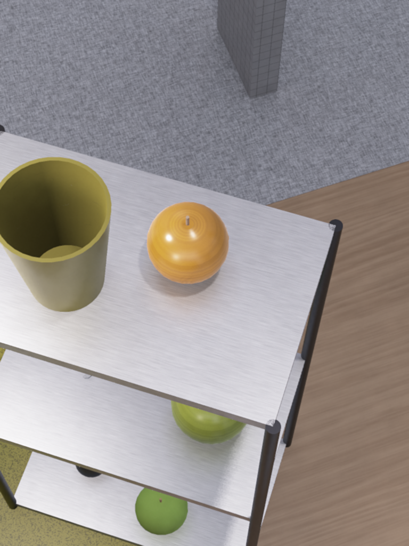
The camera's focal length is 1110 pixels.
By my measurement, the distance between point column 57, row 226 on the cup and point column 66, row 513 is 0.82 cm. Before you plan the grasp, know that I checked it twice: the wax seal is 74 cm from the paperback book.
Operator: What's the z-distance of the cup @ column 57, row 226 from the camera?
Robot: ~84.2 cm.
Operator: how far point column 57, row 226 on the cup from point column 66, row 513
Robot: About 56.4 cm, going by the photo. Is 0.82 cm a typo?
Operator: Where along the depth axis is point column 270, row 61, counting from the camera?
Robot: ~260.7 cm.
